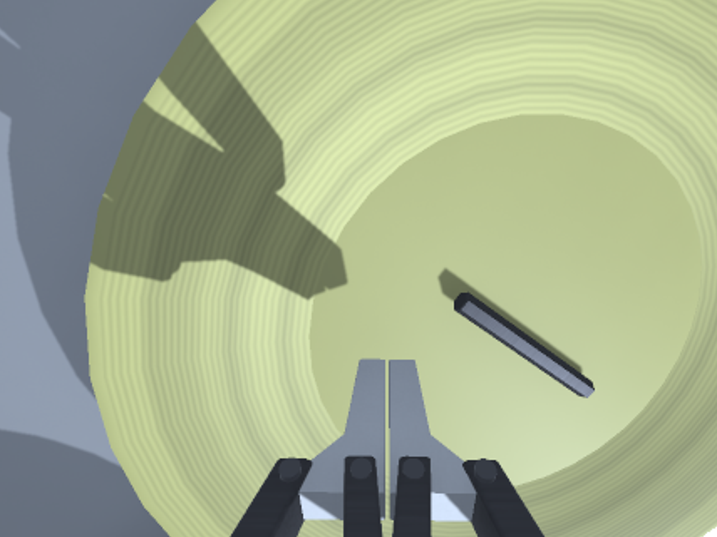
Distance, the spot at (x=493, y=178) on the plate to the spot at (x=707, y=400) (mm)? 141
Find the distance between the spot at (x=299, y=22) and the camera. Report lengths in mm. 85
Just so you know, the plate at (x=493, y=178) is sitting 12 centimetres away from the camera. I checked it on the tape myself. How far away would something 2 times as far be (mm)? 240
